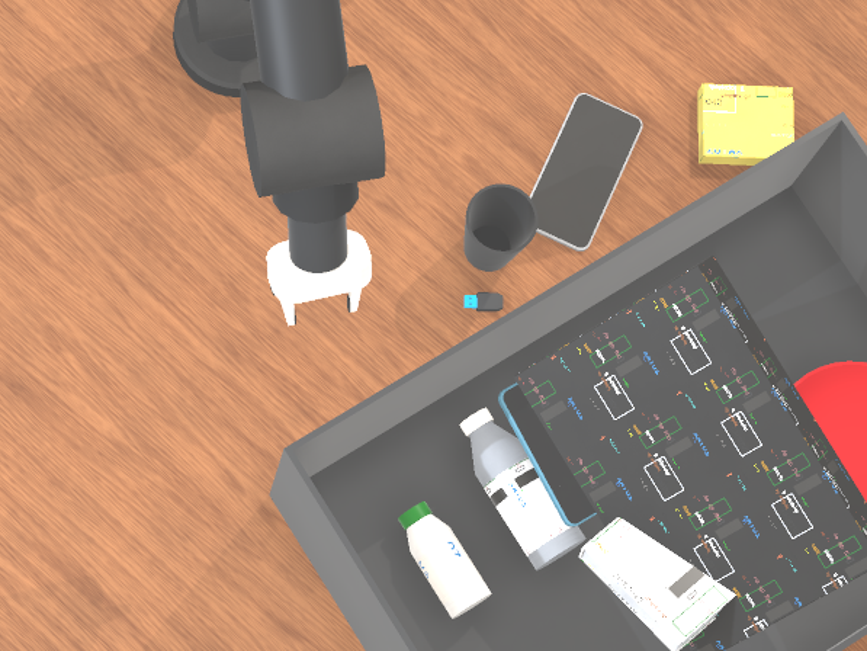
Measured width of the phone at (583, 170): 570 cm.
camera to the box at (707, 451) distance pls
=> Estimated at 281 cm.
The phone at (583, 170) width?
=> That 570 cm doesn't fit this picture. I'd estimate 7 cm.
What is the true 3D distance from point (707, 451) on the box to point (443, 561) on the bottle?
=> Roughly 28 cm.
